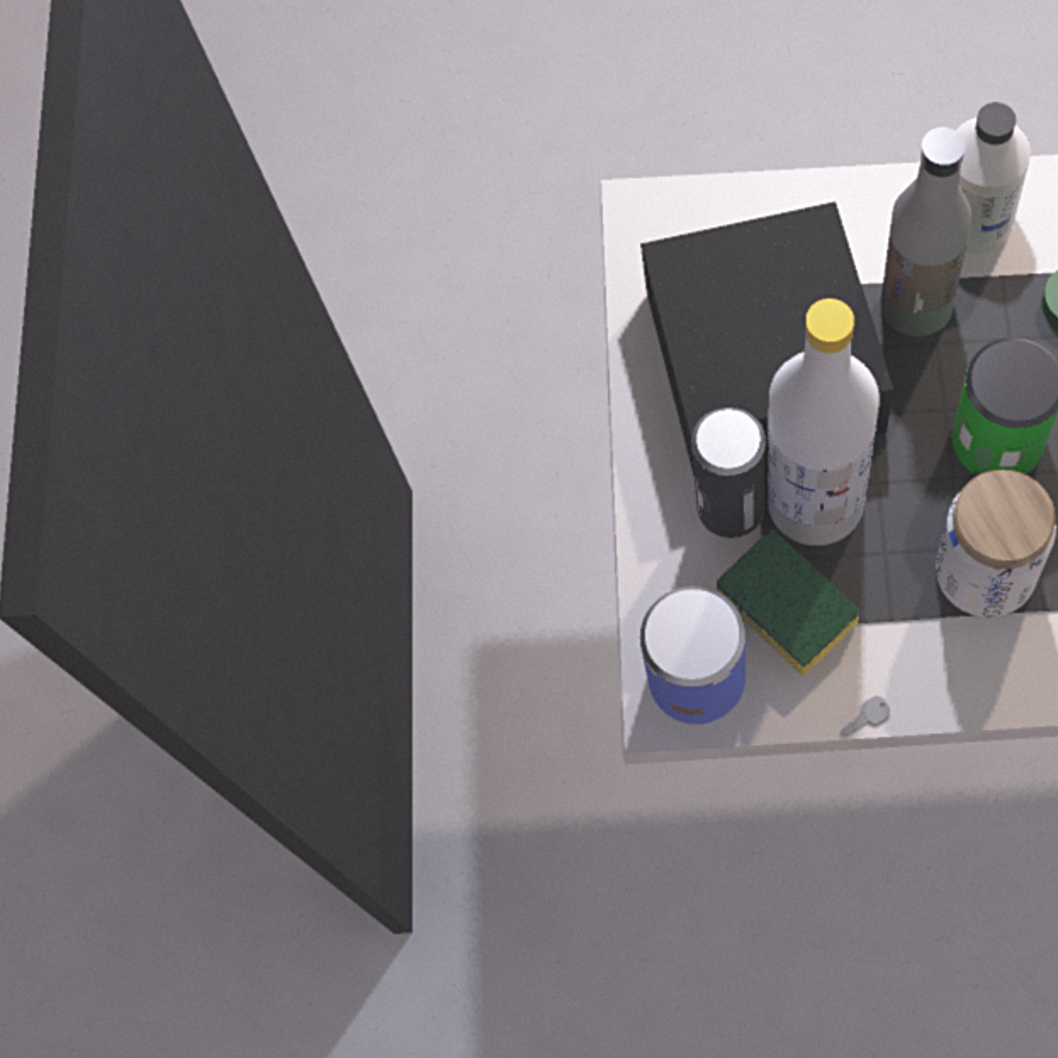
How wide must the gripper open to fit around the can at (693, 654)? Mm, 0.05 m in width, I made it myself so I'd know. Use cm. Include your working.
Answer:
Real span: about 5.0 cm, as given
There's nothing to calculate: the width is 5.0 cm.
